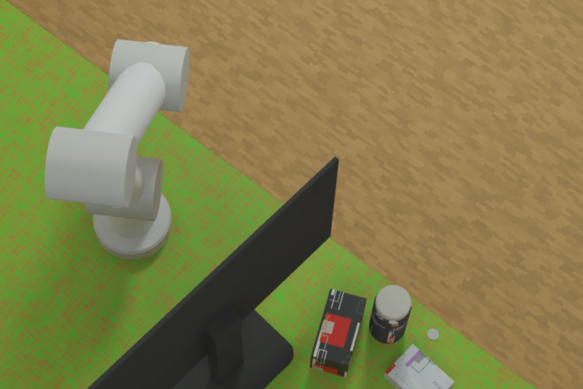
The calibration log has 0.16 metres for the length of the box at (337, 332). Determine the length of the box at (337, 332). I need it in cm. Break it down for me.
Actual size = 16.0 cm (as stated)
No estimate is needed, so the answer is 16.0 cm.
